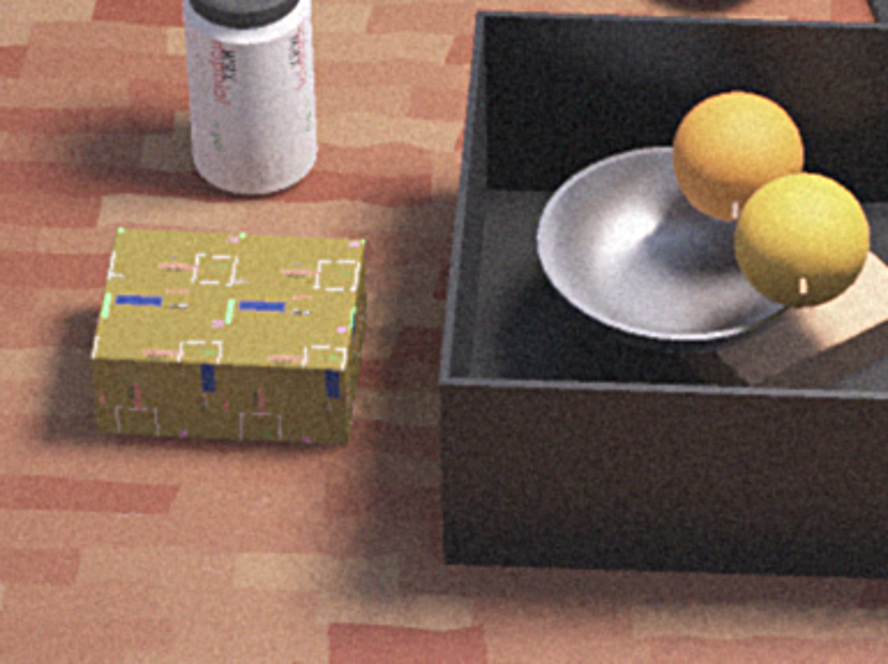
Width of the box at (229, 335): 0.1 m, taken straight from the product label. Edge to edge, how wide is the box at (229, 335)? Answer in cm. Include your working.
True size = 10.0 cm (as stated)
No estimate is needed, so the answer is 10.0 cm.
